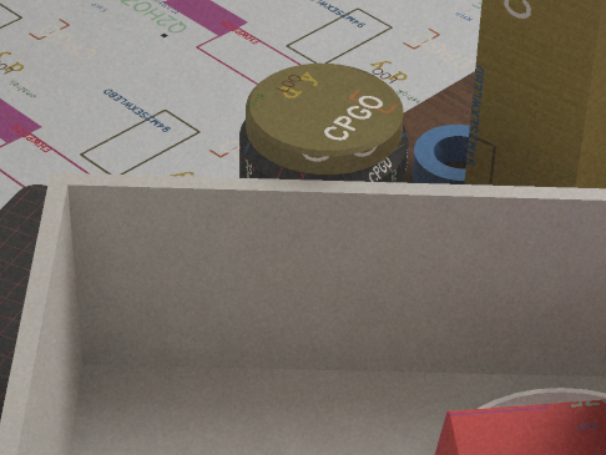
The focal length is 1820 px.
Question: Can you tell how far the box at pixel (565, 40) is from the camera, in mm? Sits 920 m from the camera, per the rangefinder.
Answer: 920 m can't be right. It looks like about 918 millimetres.

